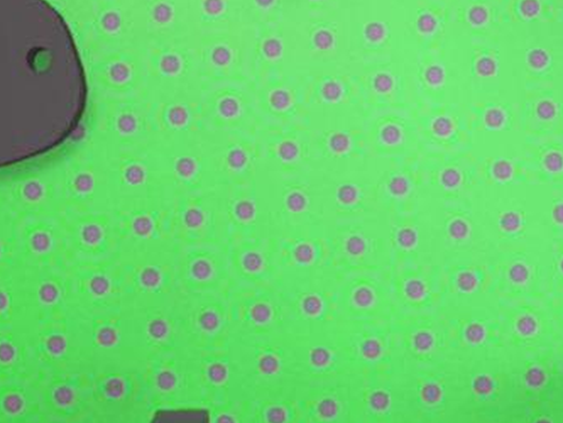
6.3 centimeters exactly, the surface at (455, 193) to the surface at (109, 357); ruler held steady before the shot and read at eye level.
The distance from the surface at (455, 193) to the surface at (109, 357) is 6.3 centimeters.
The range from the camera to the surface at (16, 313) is 14.5 centimeters.
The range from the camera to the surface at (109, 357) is 14.3 centimeters.
